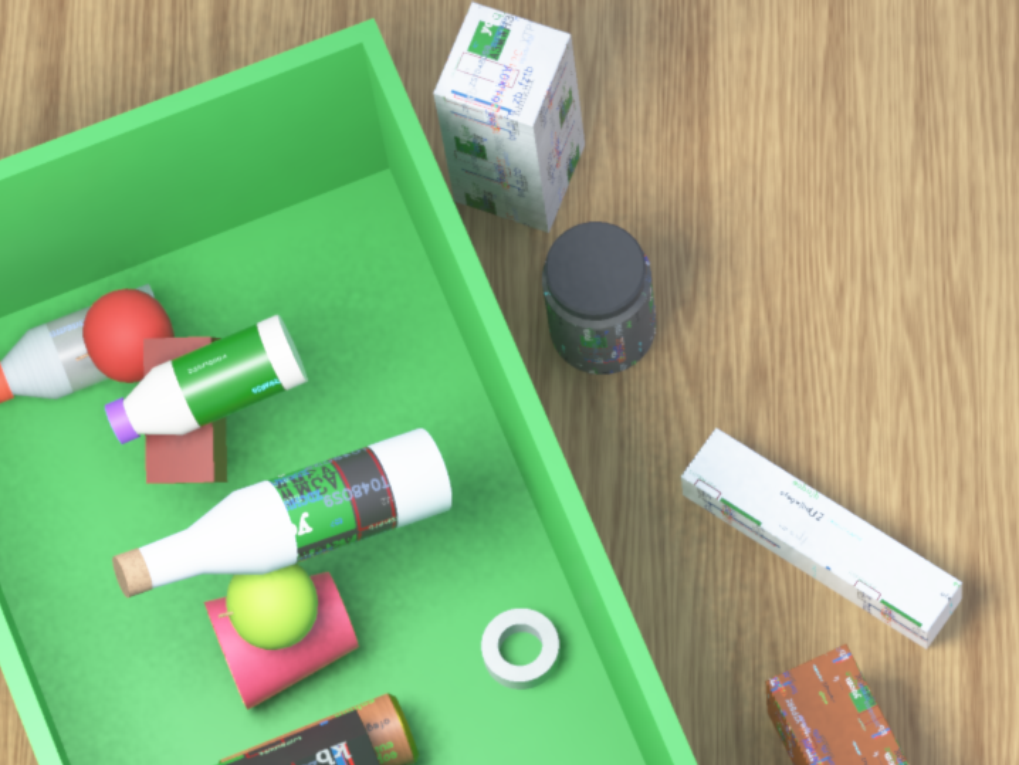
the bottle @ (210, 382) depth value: 3.64 m
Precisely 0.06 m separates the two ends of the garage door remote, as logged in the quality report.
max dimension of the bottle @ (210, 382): 0.14 m
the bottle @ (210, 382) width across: 0.05 m
